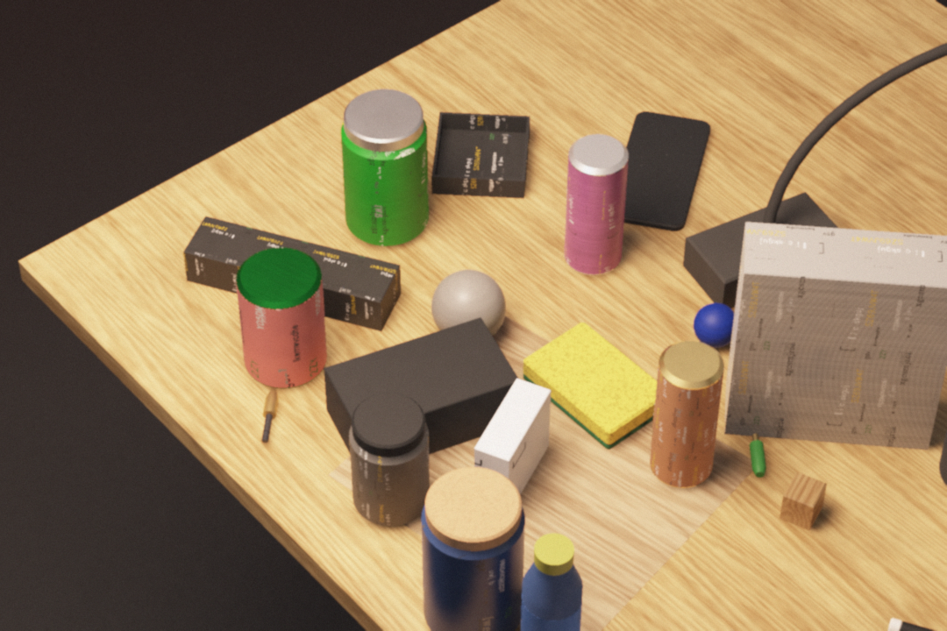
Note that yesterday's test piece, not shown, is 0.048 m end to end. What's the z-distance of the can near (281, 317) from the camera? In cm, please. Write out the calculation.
Real span: about 12.5 cm
Endpoints: (276, 247), (285, 387)
Apparent span = sqrt((285 - 276)^2 + (387 - 247)^2) = 140 px
Focal length: about 2330 px
Depth = focal length * real span / apparent span = 2330 * 12.5 / 140 = 208.0 cm
